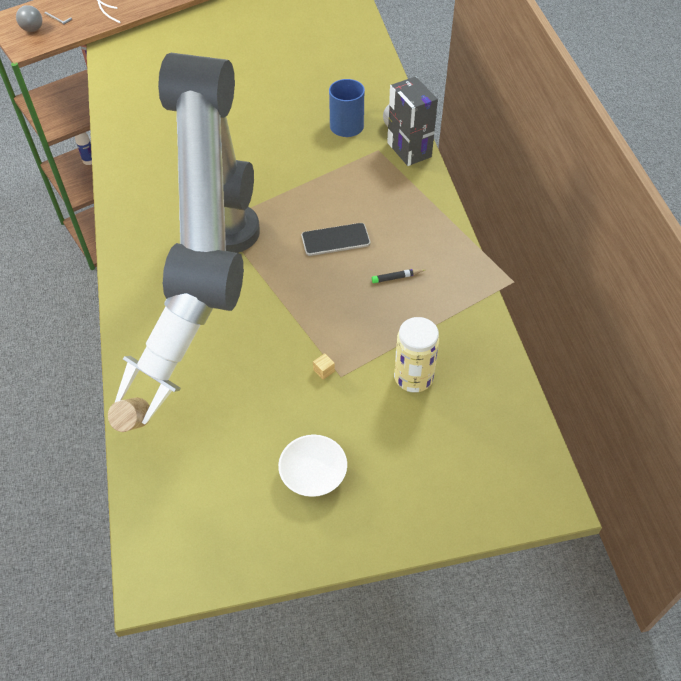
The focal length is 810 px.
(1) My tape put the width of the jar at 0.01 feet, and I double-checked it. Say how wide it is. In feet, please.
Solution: I think there's been a mix-up: it looks like 0.2 feet, not 0.01 feet.
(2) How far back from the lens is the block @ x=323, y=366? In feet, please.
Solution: 5 feet
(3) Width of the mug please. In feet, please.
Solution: 0.3 feet
